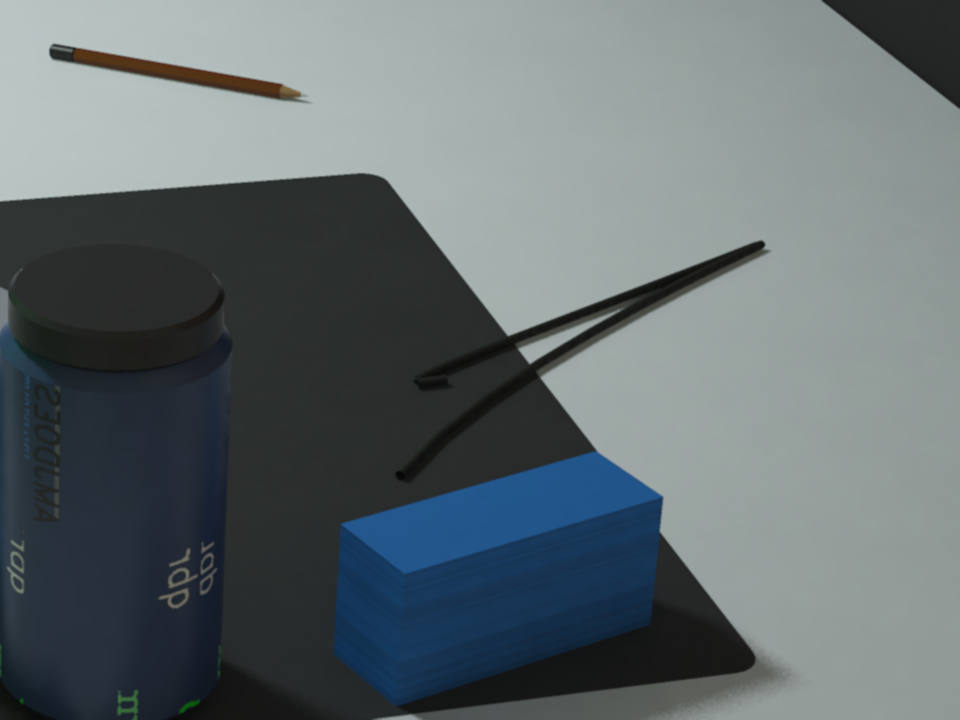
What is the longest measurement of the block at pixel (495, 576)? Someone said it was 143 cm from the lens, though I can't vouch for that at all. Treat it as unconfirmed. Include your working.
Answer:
Distance ≈ 117.3 cm
Edge pixels: (335, 624), (659, 531)
Apparent span = sqrt((659 - 335)^2 + (624 - 531)^2) = 337 px
Focal length ≈ 3260 px
True span = distance * apparent span / focal length = 117.3 * 337 / 3260 = 12.1 cm
